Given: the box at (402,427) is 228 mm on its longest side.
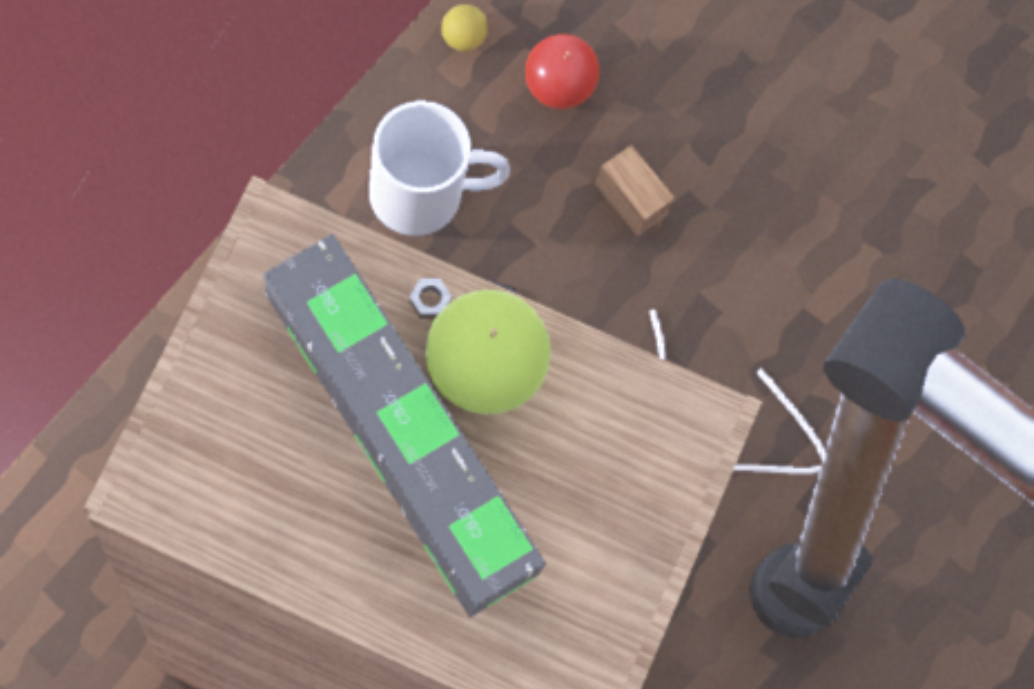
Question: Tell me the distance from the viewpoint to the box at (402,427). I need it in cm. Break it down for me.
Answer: True span = 22.8 cm (as stated)
Edges: (293, 257), (509, 592)
Span in the image = sqrt((509 - 293)^2 + (592 - 257)^2) = 399 px
Focal length ≈ 2140 px
Distance = focal length * true span / span in the image = 2140 * 22.8 / 399 = 122.3 cm
